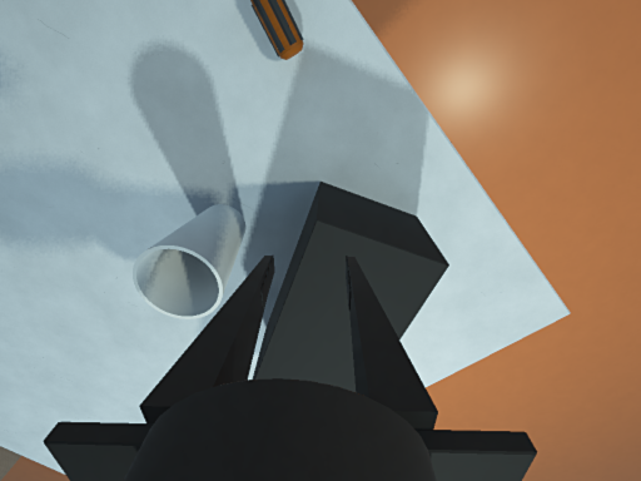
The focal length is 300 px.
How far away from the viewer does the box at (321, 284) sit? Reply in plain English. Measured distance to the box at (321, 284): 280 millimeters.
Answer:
Depth: 280 millimeters.
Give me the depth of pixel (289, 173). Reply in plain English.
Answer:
350 millimeters from the camera.
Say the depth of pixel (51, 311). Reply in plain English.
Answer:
457 millimeters from the camera.
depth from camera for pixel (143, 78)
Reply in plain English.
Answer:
Depth: 309 millimeters.
